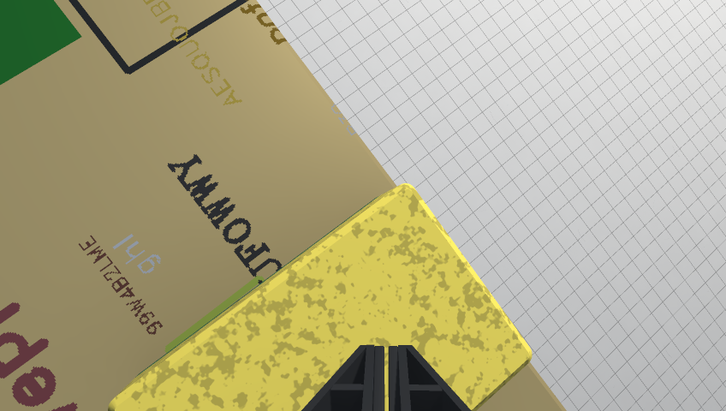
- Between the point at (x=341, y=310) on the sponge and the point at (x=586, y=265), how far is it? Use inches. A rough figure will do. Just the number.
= 35
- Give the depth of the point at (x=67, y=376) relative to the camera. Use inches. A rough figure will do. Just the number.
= 6
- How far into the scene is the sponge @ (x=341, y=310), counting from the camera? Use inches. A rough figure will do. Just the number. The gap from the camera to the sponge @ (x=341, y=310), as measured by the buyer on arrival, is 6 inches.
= 6
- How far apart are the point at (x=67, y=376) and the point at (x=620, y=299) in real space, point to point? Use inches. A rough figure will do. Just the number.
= 40
